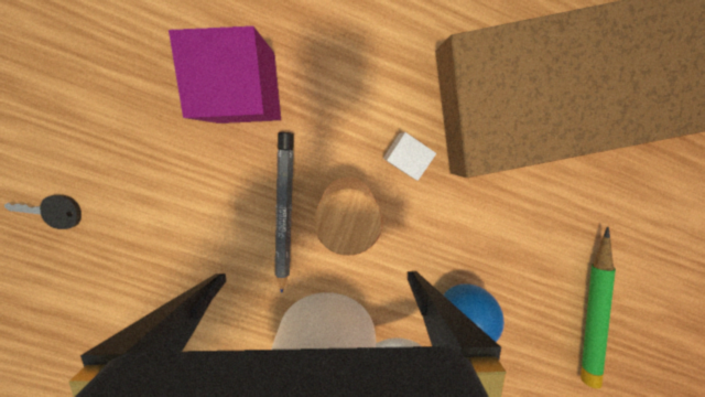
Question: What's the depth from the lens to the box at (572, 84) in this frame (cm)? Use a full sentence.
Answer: The distance from the camera to the box at (572, 84) is 15.8 cm.

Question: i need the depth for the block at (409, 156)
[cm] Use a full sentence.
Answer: The camera sees the block at (409, 156) at a depth of 17.2 cm.

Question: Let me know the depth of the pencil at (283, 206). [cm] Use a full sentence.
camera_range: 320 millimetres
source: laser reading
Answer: Seen from the camera, the pencil at (283, 206) lies at a depth of 32 cm.

